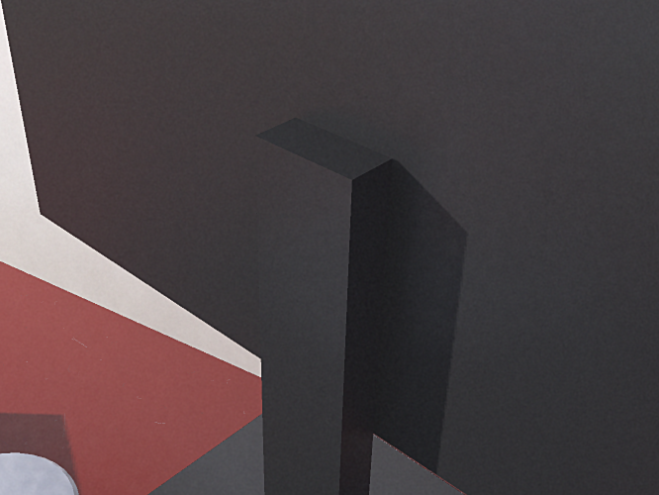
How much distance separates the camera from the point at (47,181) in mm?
599 millimeters
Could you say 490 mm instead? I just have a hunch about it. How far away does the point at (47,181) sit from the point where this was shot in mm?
599 millimeters
